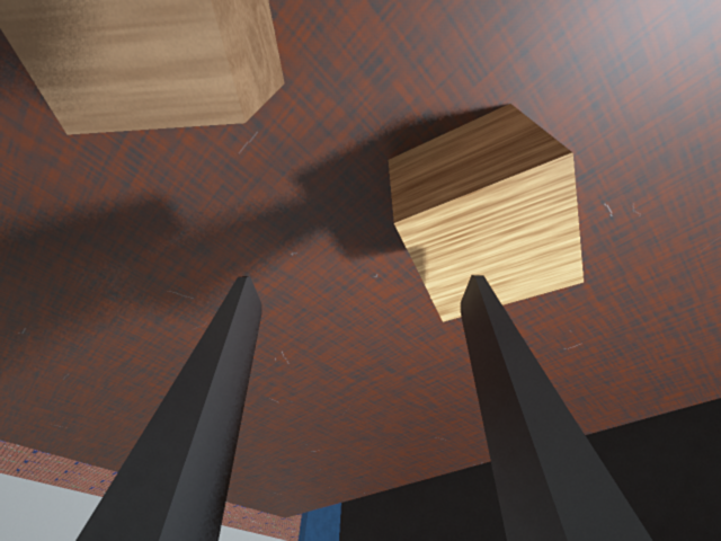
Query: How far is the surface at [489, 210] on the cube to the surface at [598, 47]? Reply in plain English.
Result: From the surface at [489, 210] on the cube to the surface at [598, 47] it is 0.072 m.
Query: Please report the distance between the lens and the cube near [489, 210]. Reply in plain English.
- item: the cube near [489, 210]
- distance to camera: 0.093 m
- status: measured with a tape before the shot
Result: The camera is separated from the cube near [489, 210] by 0.093 m.
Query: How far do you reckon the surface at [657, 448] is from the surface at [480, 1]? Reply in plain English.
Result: Between the surface at [657, 448] and the surface at [480, 1], the distance is 0.45 m.
